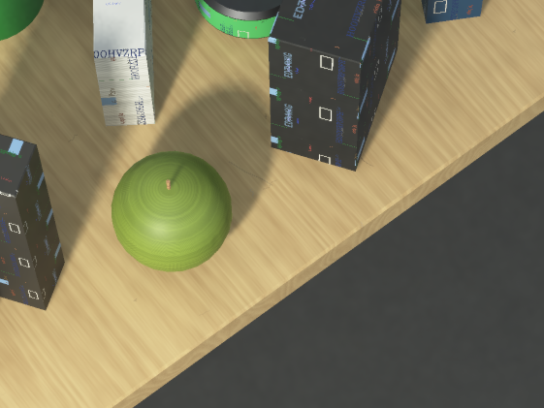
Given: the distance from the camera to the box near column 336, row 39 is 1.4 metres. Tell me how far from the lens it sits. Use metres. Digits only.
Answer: 1.4
